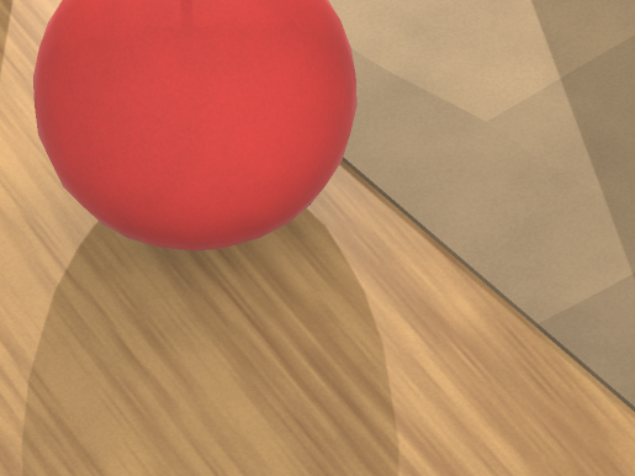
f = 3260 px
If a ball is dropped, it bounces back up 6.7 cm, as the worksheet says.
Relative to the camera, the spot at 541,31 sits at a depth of 80.2 cm.
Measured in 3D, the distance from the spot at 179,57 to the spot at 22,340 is 7.7 cm.
